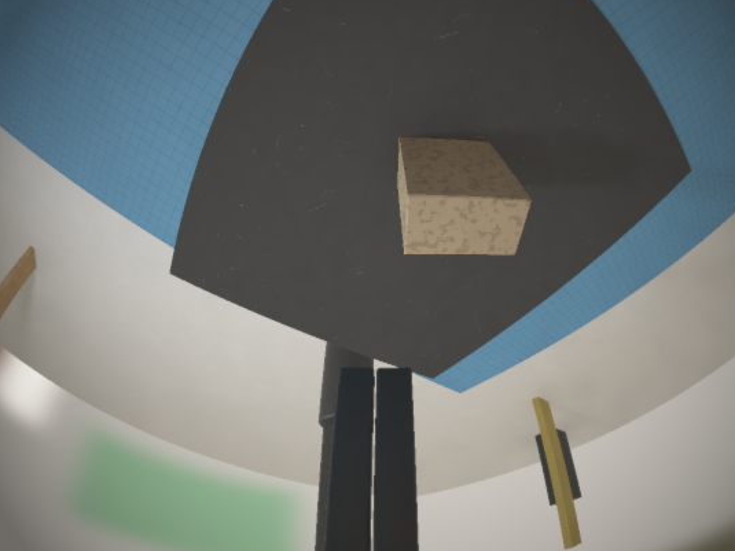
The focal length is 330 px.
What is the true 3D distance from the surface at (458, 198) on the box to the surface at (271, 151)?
about 0.14 m
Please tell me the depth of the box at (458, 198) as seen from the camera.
about 0.15 m
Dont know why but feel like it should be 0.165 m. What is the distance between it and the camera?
about 0.15 m
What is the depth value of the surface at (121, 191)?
about 0.238 m
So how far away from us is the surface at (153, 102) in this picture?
about 0.188 m
